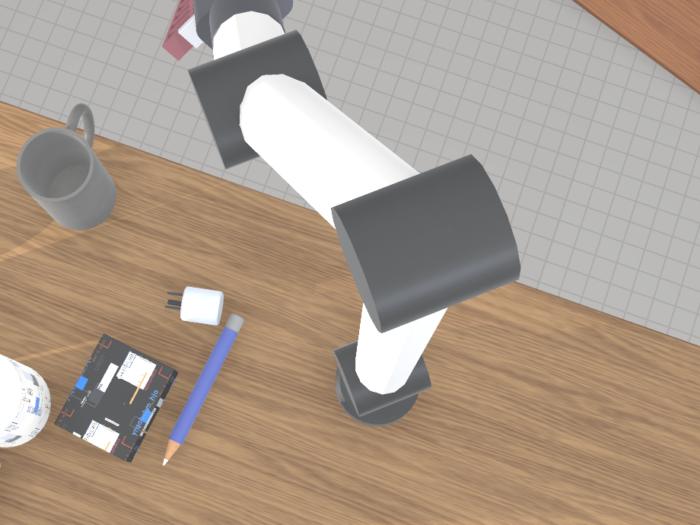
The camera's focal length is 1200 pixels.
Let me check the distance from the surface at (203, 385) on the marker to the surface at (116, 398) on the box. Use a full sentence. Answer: The 3D distance between the surface at (203, 385) on the marker and the surface at (116, 398) on the box comes to 76 millimetres.
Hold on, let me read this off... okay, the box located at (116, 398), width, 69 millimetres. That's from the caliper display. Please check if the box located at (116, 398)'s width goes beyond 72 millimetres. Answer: Nope.
